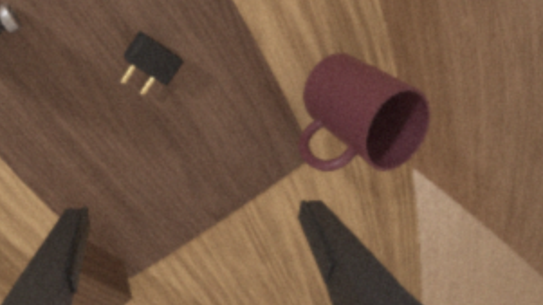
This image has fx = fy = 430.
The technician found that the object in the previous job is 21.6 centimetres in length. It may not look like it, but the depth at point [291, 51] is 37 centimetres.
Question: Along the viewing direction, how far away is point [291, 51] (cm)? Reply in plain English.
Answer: That's given as 37 centimetres.

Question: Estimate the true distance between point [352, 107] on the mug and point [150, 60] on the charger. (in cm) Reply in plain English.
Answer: 15.7 centimetres

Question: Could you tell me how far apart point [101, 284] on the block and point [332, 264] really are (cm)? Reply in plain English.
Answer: 27.2 centimetres

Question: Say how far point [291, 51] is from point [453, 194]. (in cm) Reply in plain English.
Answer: It comes to 75.8 centimetres.

